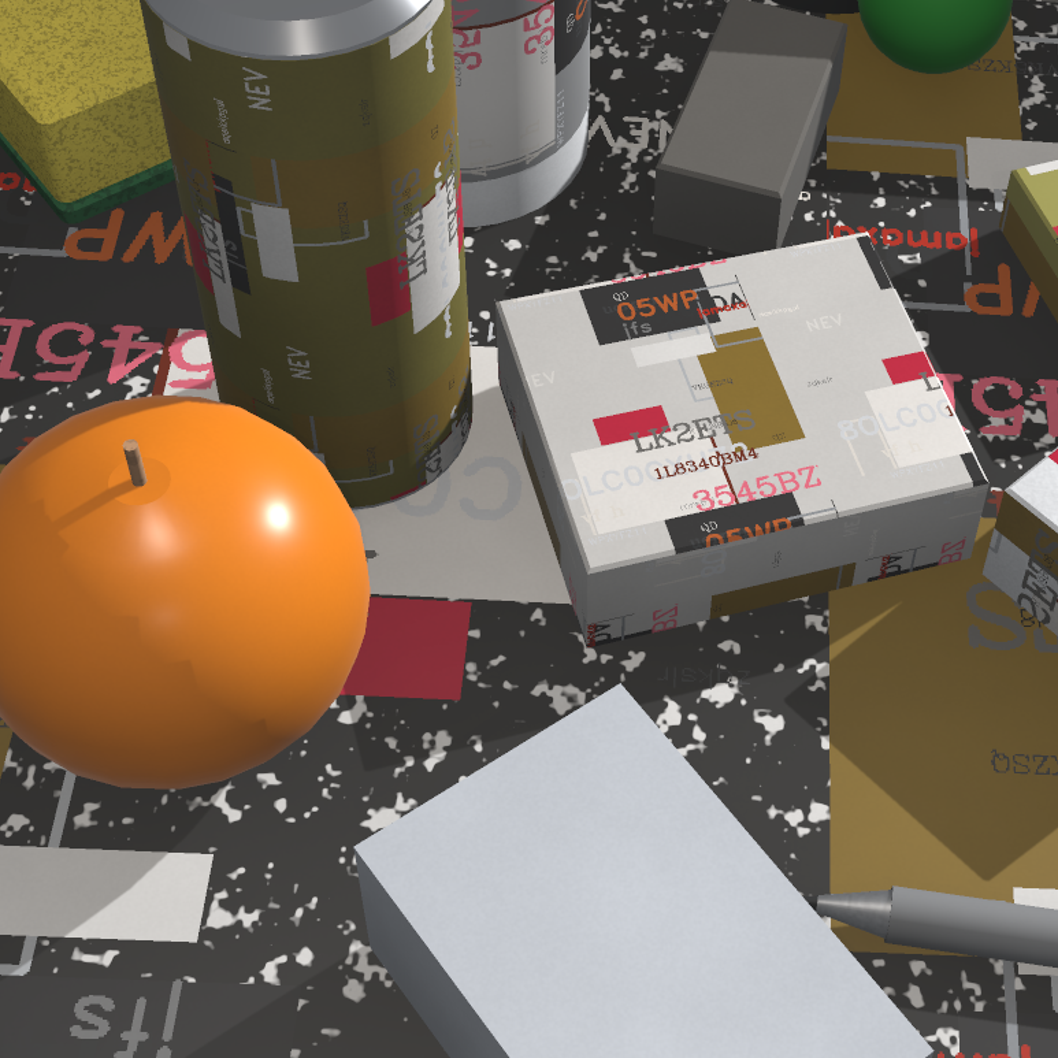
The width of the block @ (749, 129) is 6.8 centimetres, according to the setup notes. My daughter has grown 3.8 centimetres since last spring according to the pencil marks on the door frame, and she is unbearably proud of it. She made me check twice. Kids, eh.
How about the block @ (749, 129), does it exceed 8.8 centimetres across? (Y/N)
N.
